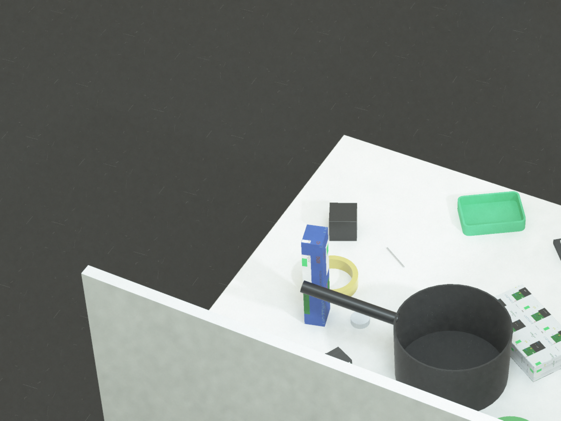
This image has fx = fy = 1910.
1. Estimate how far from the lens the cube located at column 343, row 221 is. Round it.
Somewhere near 11 feet.
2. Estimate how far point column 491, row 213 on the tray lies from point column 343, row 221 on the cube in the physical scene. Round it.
They're about 1 foot apart.
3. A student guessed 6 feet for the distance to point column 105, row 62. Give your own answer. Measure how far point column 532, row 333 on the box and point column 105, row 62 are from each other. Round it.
Close to 7 feet.
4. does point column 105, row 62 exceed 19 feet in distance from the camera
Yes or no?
no
